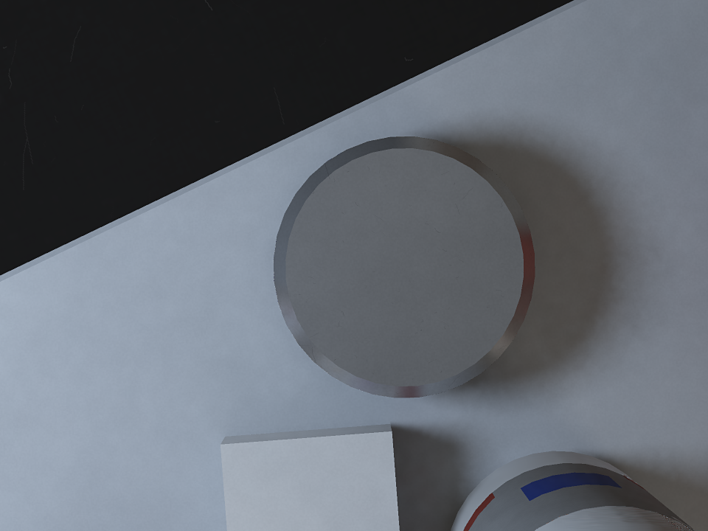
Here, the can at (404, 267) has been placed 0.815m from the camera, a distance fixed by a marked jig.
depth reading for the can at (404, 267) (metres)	0.815
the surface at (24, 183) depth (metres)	1.951
